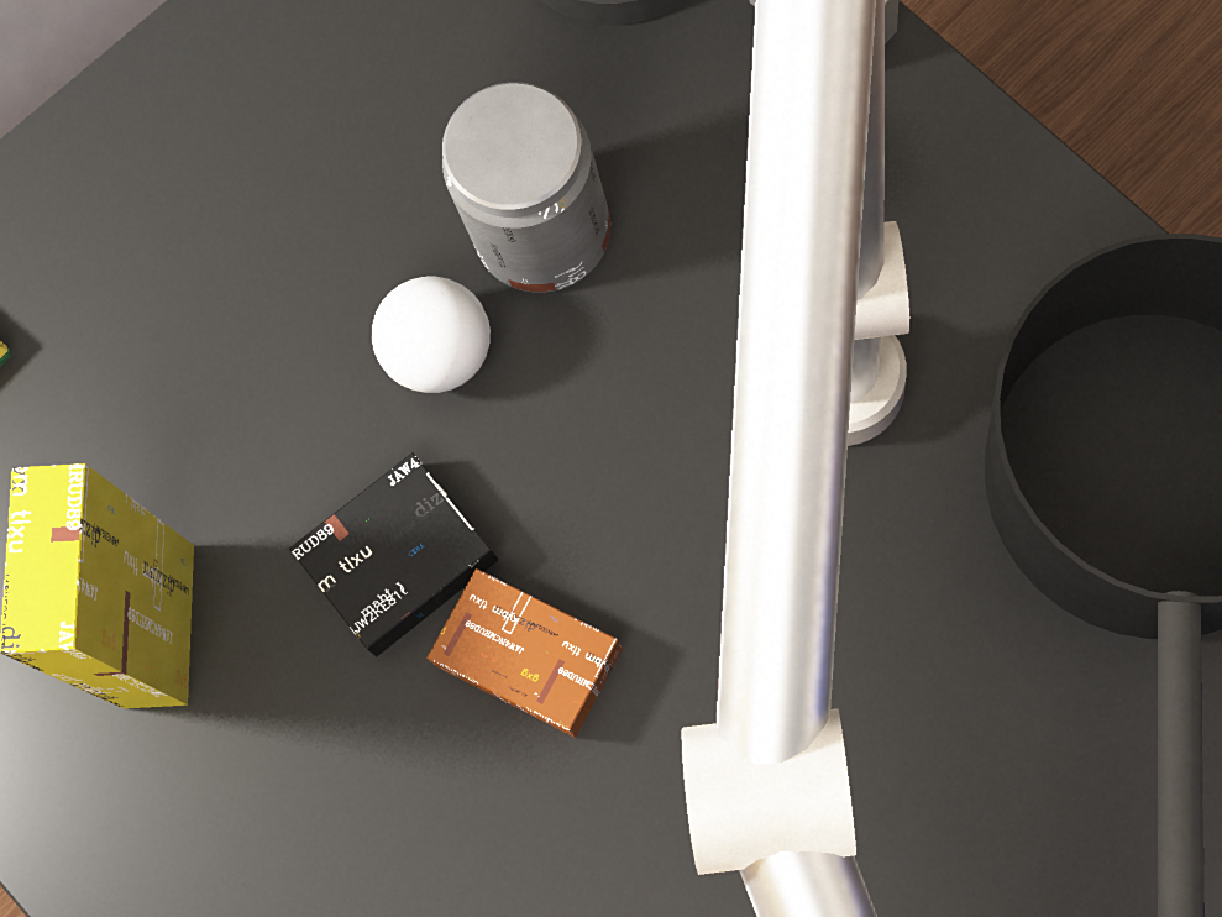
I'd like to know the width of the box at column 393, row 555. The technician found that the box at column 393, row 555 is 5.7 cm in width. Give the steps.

Actual span = 5.7 cm (given)
So the width is 5.7 cm.
